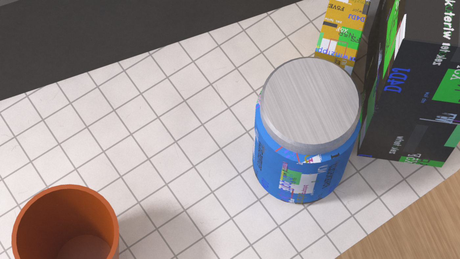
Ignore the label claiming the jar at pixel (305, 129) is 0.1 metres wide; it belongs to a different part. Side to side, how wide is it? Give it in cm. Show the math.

Depth ≈ 52.0 cm
Opposite edges: (254, 127), (358, 133)
Apparent size = √((358 - 254)² + (133 - 127)²) = 104 px
Focal length ≈ 820 px
Physical size = depth × apparent size / focal length = 52.0 × 104 / 820 = 6.6 cm
